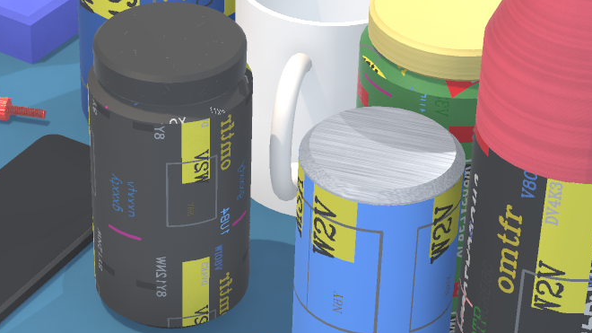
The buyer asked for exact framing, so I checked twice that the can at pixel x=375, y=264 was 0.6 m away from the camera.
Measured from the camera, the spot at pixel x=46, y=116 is 0.797 m away.
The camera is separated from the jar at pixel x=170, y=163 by 0.636 m.
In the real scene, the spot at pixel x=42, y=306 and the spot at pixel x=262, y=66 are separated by 0.123 m, point to point.
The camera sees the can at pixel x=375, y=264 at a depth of 0.6 m.
